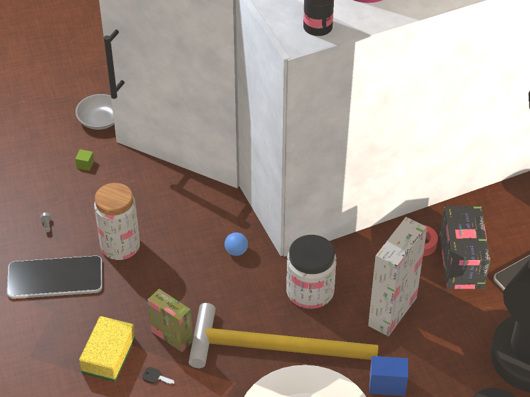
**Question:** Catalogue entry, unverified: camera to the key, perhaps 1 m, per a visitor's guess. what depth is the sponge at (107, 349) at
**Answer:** Approximately 2 m

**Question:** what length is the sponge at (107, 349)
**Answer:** Approximately 0.1 m

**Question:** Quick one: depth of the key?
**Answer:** Approximately 2 m

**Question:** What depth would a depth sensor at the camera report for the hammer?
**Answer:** Approximately 2 m

